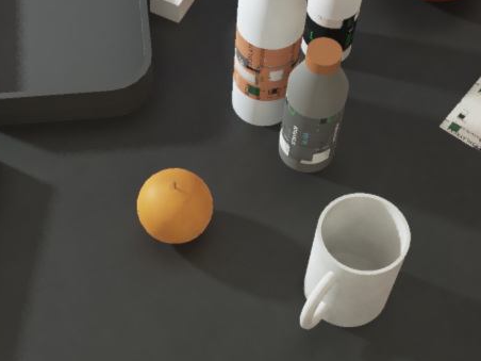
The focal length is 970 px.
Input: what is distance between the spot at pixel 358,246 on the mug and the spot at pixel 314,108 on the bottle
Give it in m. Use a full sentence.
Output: The spot at pixel 358,246 on the mug and the spot at pixel 314,108 on the bottle are 0.13 metres apart.
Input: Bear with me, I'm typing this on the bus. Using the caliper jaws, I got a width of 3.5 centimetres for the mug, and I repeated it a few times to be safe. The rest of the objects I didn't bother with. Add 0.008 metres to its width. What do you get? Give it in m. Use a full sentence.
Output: That would be 0.043 metres.
